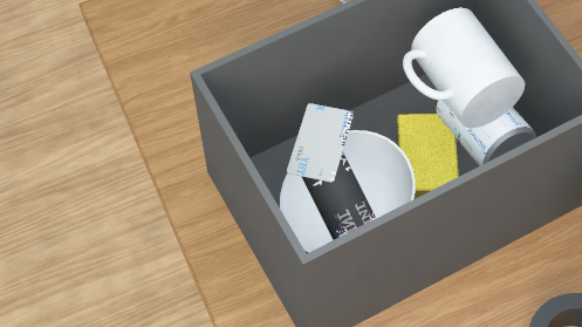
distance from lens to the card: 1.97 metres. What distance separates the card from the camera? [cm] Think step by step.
Distance from the camera = 197.0 cm (as stated)
No estimate is needed, so the answer is 197.0 cm.
